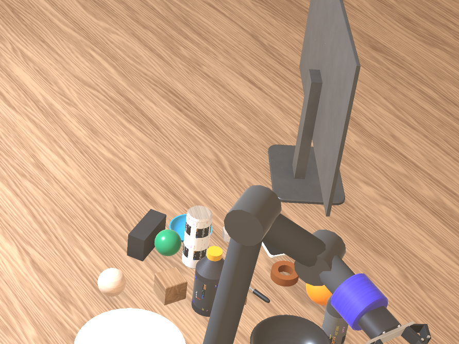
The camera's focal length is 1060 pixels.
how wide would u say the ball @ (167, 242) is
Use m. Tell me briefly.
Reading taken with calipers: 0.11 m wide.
Based on your figure, 0.11 meters.
